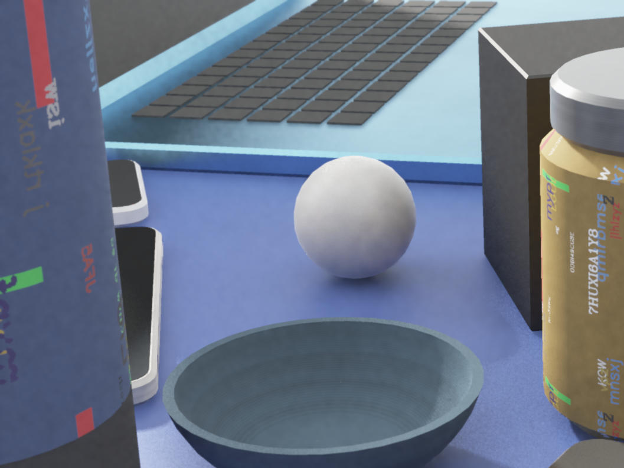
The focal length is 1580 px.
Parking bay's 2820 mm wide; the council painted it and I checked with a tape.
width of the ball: 42 mm.
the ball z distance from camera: 527 mm.
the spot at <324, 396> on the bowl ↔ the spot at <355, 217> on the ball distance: 95 mm.
